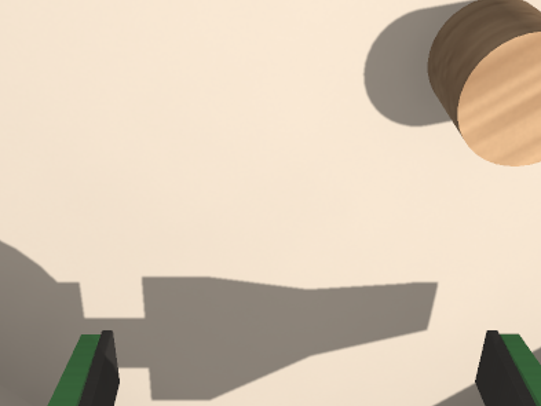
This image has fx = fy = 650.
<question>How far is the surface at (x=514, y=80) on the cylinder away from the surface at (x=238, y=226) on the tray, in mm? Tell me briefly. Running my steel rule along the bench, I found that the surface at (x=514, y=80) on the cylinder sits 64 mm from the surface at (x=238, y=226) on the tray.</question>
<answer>It's 64 mm.</answer>
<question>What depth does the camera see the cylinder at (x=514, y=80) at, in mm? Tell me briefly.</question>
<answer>That's 105 mm.</answer>
